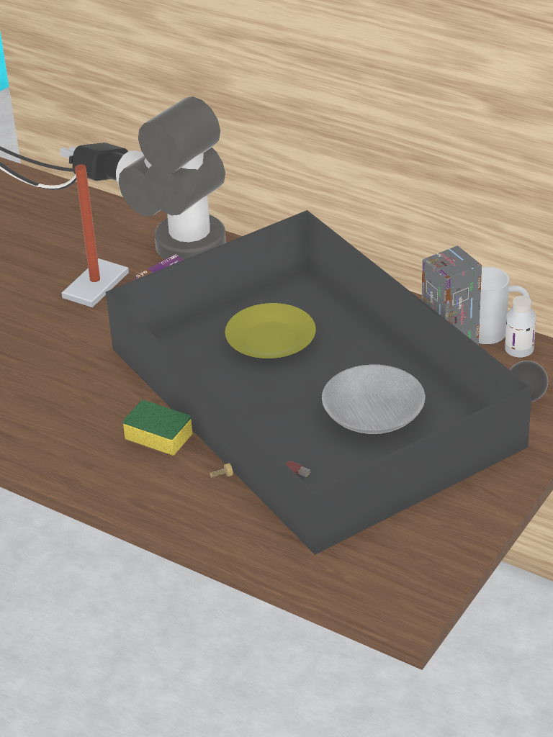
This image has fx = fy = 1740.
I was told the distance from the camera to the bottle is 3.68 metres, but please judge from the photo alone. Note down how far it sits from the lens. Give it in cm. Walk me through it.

True span ≈ 4.5 cm
Edge pixels: (506, 325), (534, 327)
Span in the image = √((534 - 506)² + (327 - 325)²) = 28 px
Depth = focal length × true span / span in the image = 1740 × 4.5 / 28 = 279.6 cm
